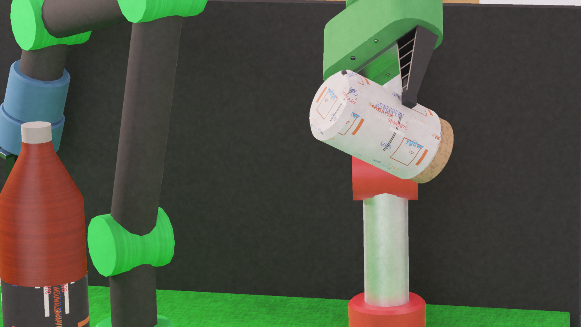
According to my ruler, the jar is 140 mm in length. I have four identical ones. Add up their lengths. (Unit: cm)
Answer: 56
